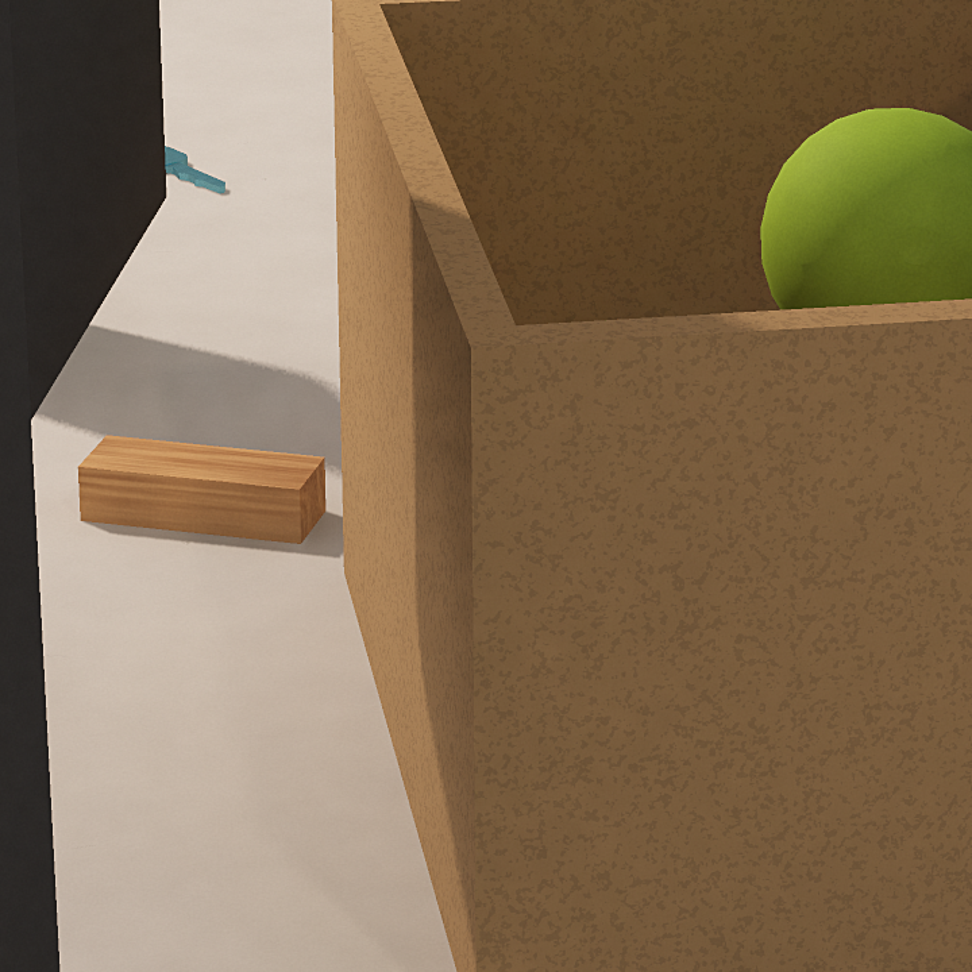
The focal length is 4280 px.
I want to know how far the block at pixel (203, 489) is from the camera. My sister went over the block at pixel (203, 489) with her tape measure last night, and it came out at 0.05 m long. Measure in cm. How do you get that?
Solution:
True size = 5.0 cm (from the question)
Edge pixels: (79, 476), (325, 501)
Size in the image = √((325 − 79)² + (501 − 476)²) = 247 px
Depth = focal length × true size ÷ size in the image = 4280 × 5.0 ÷ 247 = 86.6 cm
